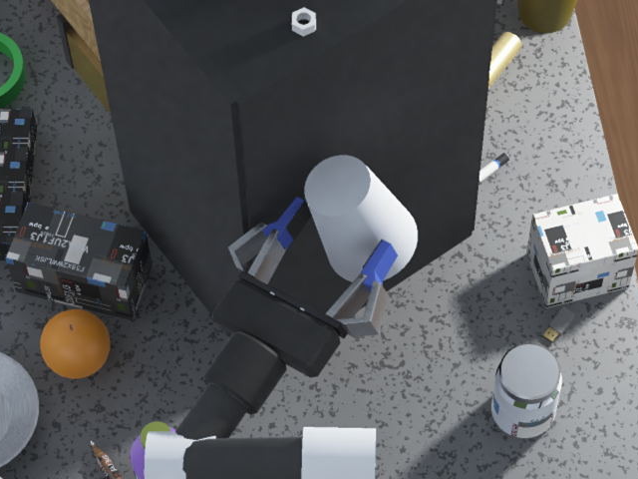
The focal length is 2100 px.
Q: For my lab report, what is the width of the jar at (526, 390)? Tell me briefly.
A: The true width of the jar at (526, 390) is 0.06 meters.
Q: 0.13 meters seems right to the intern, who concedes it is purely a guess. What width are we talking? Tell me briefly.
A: The width across the jar at (526, 390) works out to 0.06 meters.
